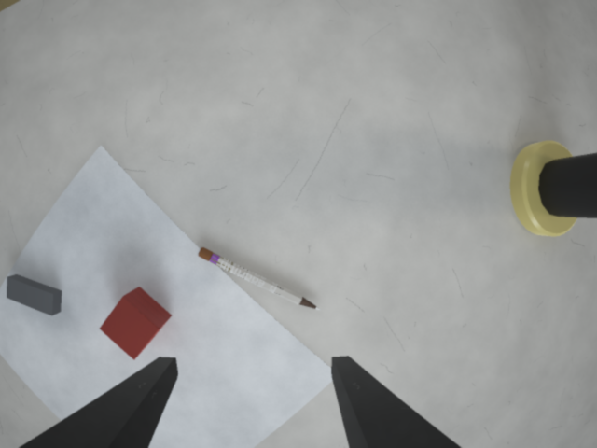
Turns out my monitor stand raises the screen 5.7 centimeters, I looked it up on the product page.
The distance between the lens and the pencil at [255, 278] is 25.7 centimeters.
